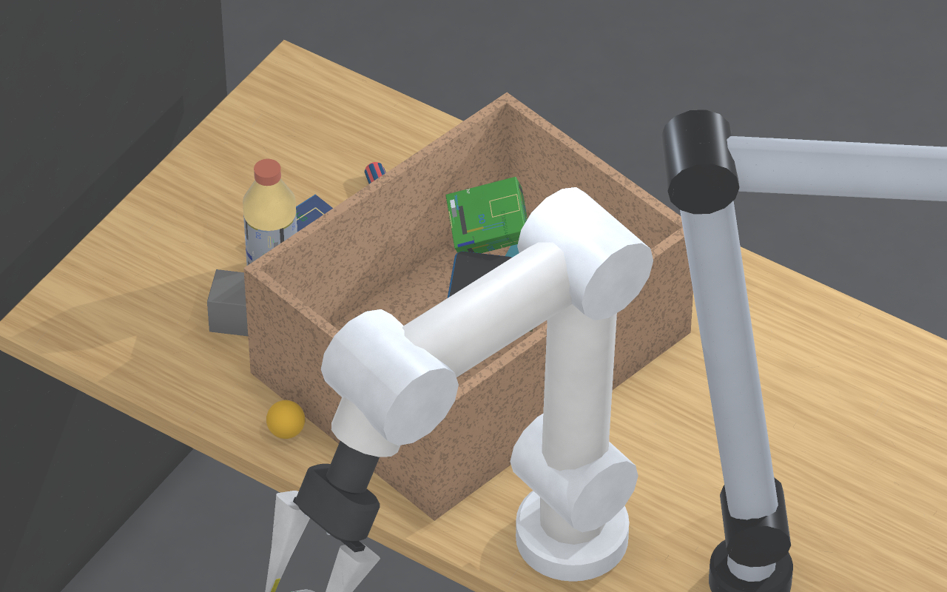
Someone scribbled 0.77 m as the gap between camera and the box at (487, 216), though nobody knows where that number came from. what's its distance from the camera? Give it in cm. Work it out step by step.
Physical span ≈ 8.6 cm
Opposite edges: (451, 226), (525, 208)
Apparent span = √((525 − 451)² + (226 − 208)²) = 76 px
Focal length ≈ 3760 px
Distance = focal length × physical span ÷ apparent span = 3760 × 8.6 ÷ 76 = 425.5 cm
